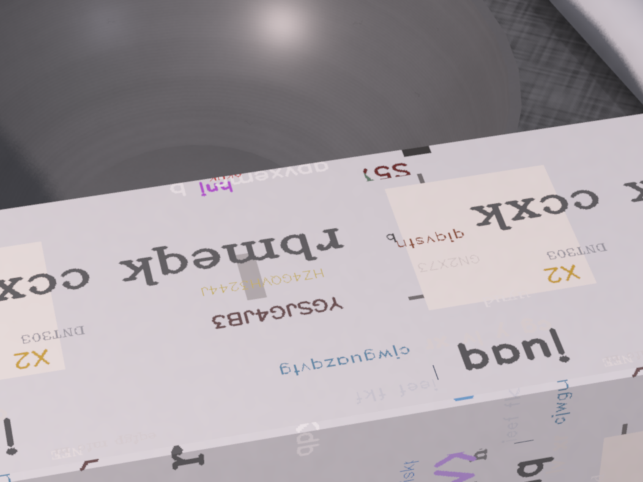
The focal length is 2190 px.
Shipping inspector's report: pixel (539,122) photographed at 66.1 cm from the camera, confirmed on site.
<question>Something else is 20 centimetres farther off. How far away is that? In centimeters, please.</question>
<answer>86.1</answer>
